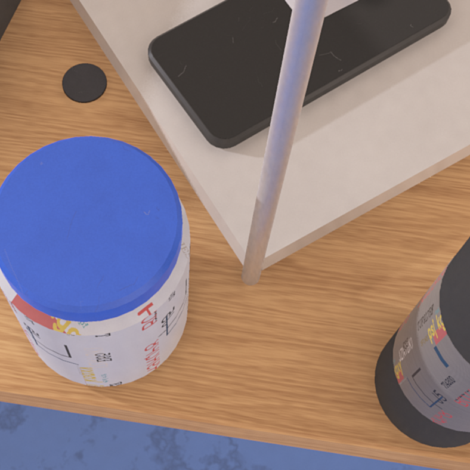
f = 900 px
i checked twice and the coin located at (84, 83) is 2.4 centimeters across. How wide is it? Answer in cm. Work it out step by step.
Actual size ~ 2.4 cm (given)
No estimate is needed, so the answer is 2.4 cm.
